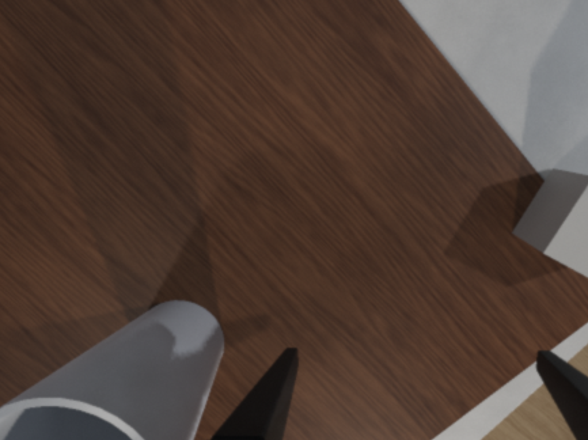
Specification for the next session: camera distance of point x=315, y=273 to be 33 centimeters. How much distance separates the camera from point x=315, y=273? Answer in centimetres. 24.4
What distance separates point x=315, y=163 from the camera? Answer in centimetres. 23.2
